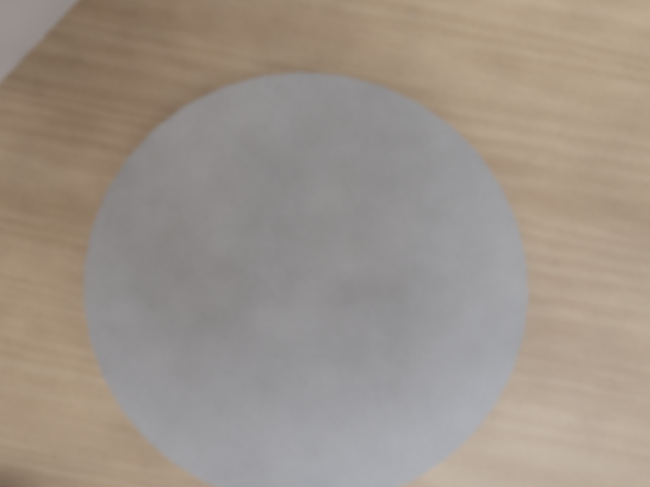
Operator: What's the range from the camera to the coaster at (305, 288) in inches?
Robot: 7.2 in
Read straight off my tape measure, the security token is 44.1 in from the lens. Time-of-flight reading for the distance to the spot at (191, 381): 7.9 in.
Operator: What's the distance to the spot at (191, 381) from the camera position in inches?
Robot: 7.9 in
